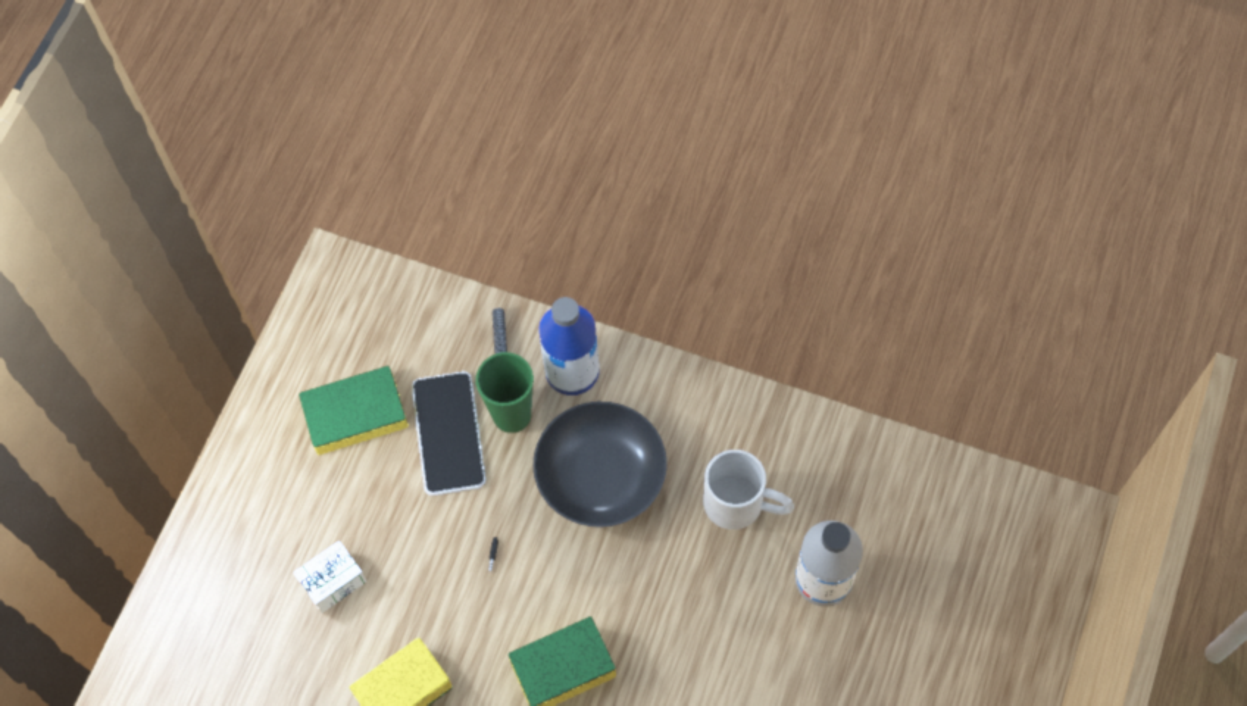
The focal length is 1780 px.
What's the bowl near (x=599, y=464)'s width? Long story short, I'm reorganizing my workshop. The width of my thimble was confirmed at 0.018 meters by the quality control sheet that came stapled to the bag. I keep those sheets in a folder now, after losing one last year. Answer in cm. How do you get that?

Distance from the camera ≈ 205.8 cm
Edges: (554, 418), (645, 509)
Span in the image = sqrt((645 - 554)^2 + (509 - 418)^2) = 129 px
Physical span = distance from the camera * span in the image / focal length = 205.8 * 129 / 1780 = 14.9 cm
